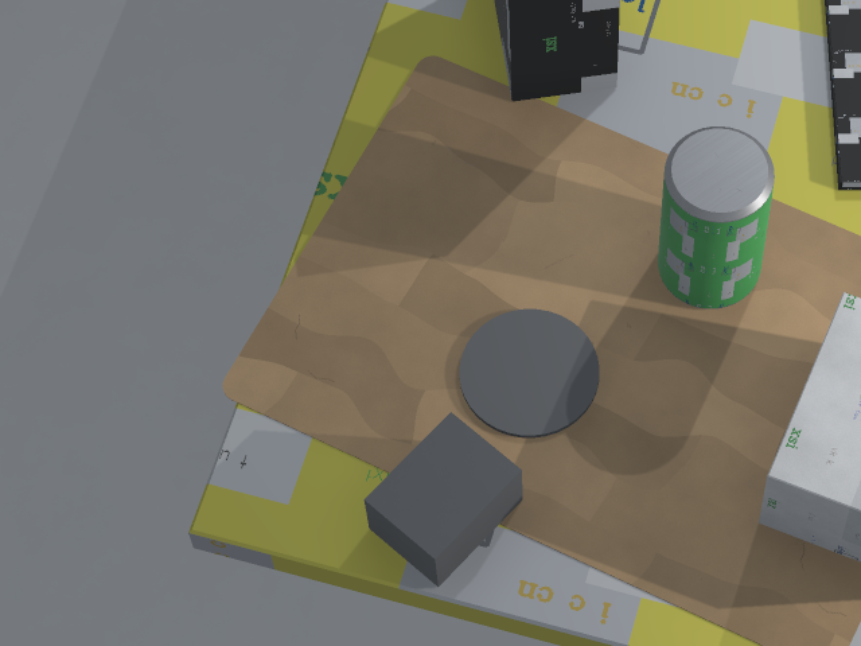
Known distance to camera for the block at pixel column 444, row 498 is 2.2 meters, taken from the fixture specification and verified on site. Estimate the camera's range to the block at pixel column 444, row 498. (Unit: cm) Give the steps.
Depth: about 220.0 cm (given)
So the depth is 220.0 cm.
